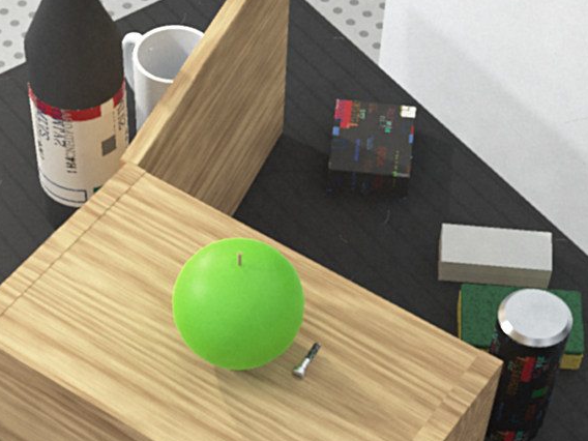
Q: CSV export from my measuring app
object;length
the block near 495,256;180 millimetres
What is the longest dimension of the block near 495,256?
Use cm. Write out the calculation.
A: Physical size ≈ 18.0 cm (your figure)
No estimate is needed, so the answer is 18.0 cm.
